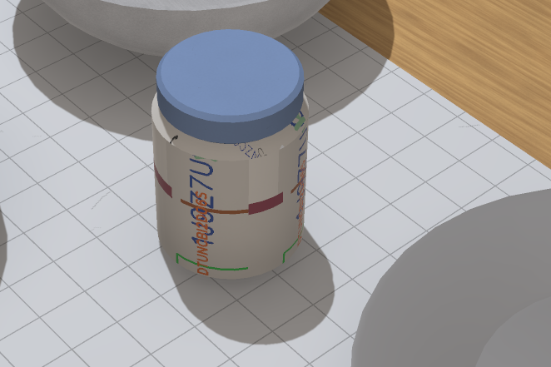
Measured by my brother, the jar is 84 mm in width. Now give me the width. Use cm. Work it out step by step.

Physical size ~ 8.4 cm, as given
So the width is 8.4 cm.
